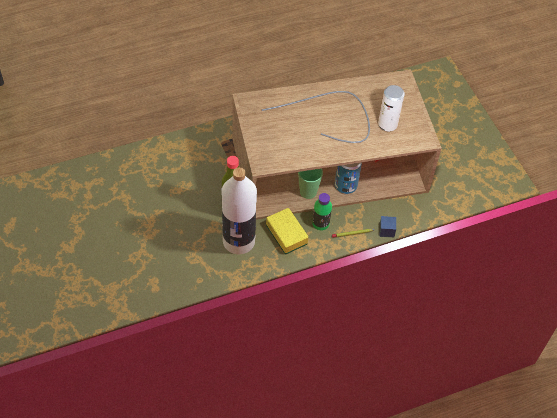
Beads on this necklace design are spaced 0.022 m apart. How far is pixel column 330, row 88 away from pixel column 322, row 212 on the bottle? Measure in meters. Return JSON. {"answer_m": 0.36}
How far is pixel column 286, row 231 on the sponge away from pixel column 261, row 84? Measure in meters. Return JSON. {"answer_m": 1.27}
